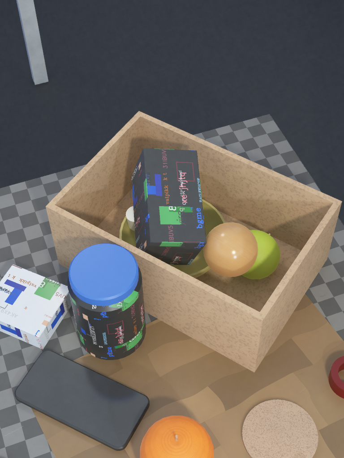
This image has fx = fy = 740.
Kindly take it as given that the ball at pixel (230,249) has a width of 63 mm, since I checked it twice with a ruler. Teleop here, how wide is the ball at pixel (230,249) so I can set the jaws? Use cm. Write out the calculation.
True size = 6.3 cm (your figure)
No estimate is needed, so the answer is 6.3 cm.
